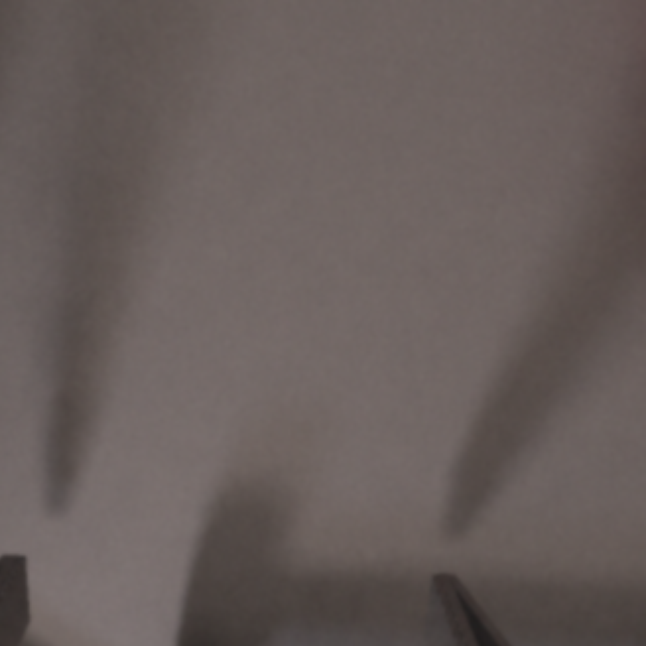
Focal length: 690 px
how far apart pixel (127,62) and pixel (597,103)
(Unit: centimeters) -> About 7.9 cm
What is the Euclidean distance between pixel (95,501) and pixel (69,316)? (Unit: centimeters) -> About 3.9 cm
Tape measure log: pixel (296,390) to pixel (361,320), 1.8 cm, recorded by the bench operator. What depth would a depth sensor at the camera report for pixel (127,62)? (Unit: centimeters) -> About 11.1 cm
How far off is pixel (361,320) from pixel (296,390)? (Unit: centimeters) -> 1.8 cm
